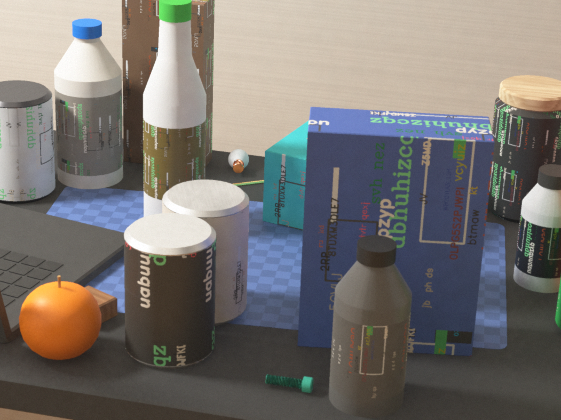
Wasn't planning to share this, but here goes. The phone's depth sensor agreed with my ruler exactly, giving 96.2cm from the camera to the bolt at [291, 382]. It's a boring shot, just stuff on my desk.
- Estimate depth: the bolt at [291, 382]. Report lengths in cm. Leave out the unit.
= 96.2
